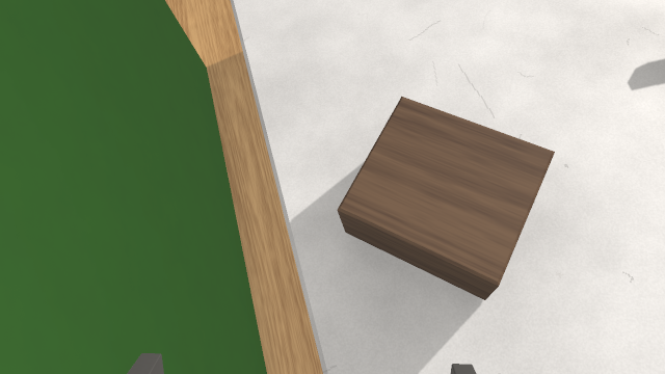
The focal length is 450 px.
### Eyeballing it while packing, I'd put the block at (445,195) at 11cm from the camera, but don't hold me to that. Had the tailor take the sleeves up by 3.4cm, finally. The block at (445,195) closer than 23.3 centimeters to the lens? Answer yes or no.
Yes

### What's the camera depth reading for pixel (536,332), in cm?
About 15.7 centimeters

